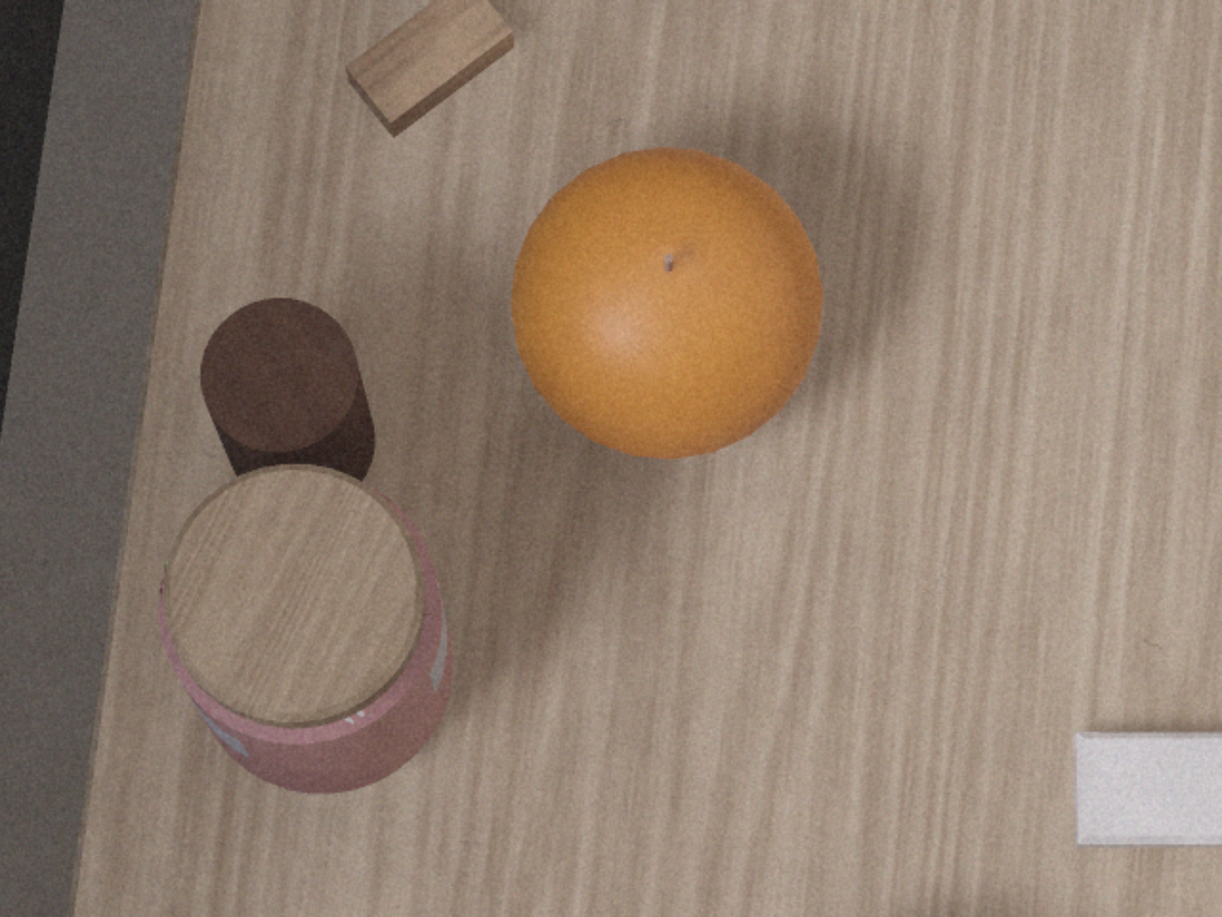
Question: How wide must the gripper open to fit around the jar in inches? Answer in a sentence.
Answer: Measured across, the jar comes to 2.7in.

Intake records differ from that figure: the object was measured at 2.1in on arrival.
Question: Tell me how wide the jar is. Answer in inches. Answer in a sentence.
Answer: The width of the jar is 2.1in.

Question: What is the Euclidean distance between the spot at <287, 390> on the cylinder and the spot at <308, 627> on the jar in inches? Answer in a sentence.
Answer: A string stretched from the spot at <287, 390> on the cylinder to the spot at <308, 627> on the jar would measure 2.4in.

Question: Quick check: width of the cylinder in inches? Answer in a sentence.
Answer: In reality, the cylinder is 1.3in wide.

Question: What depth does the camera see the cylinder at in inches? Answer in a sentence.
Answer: The cylinder sits 35.3in from the camera.

